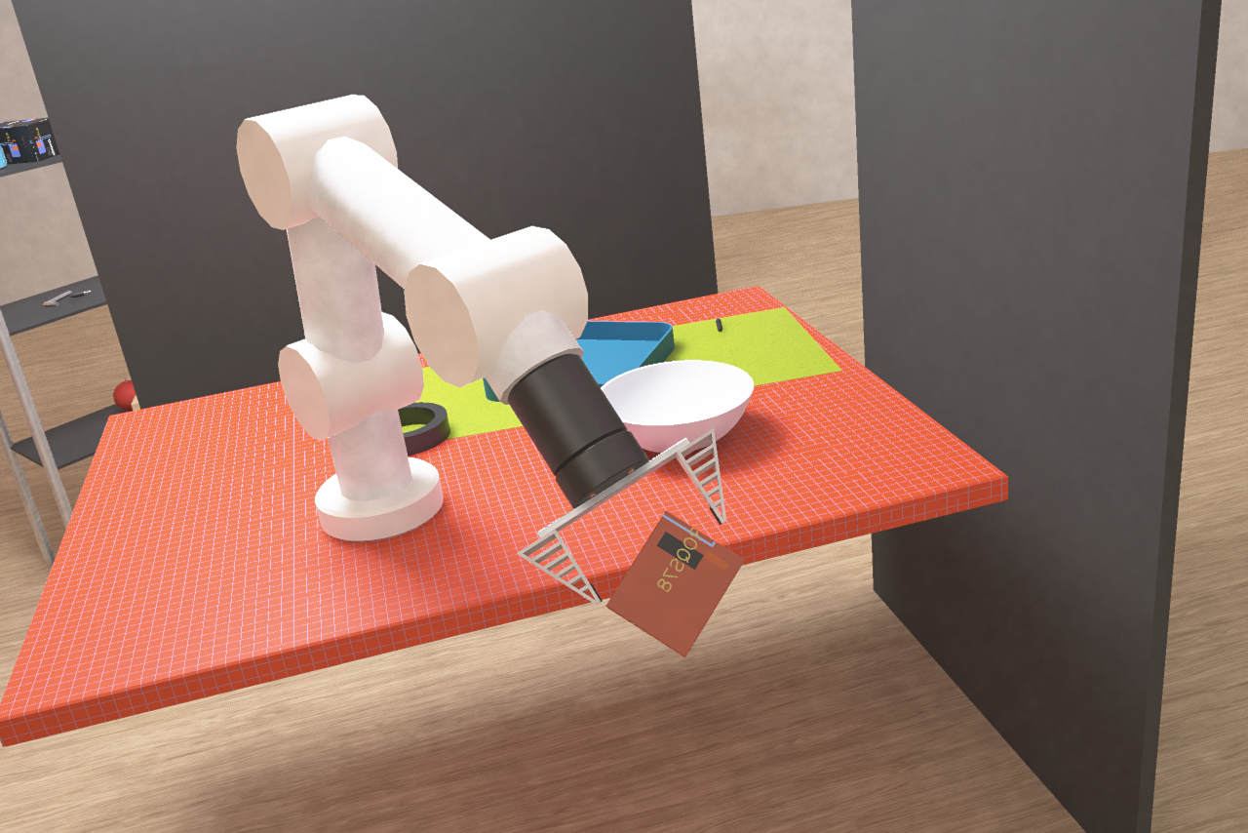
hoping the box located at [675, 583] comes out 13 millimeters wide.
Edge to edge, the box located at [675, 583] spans 68 millimeters.
